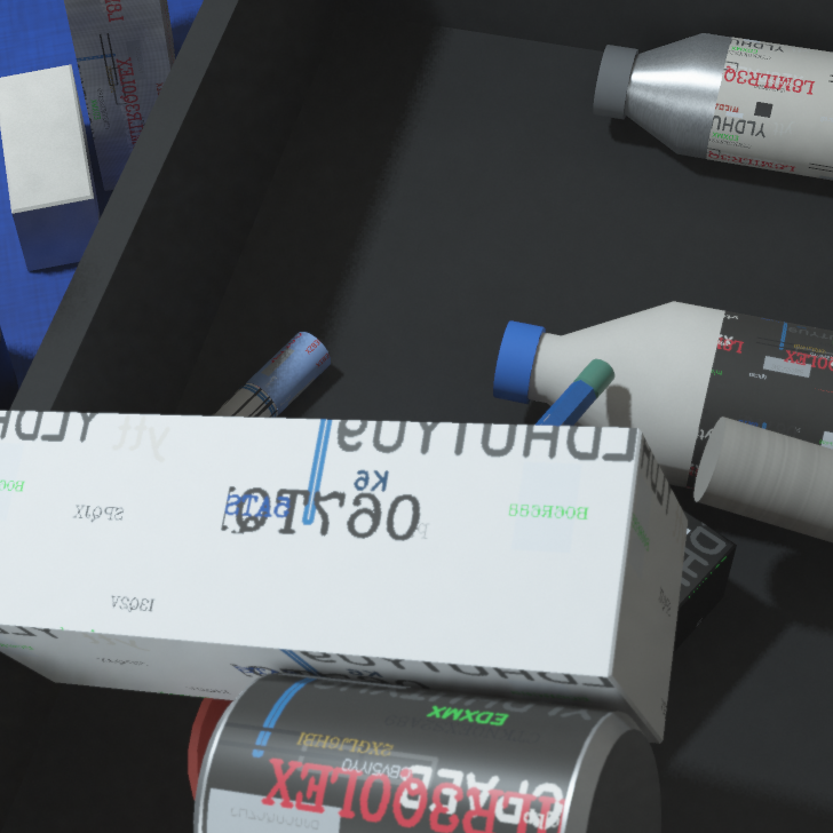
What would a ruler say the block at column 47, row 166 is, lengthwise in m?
Approx. 0.089 meters
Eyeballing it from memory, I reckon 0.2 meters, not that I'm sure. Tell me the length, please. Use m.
Approx. 0.089 meters
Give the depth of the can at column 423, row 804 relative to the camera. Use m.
Approx. 0.467 meters
